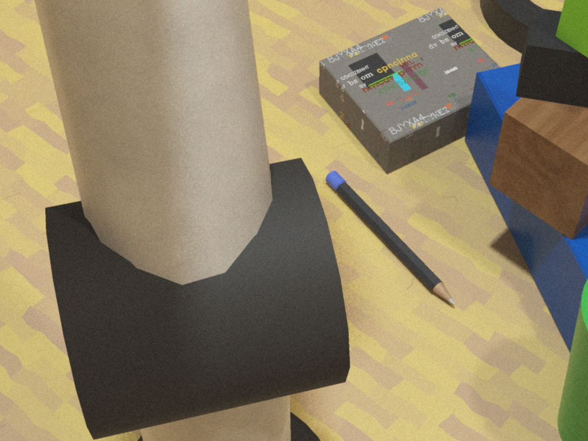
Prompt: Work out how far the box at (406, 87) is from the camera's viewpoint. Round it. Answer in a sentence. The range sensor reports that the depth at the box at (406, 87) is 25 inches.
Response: It's 25 inches away.

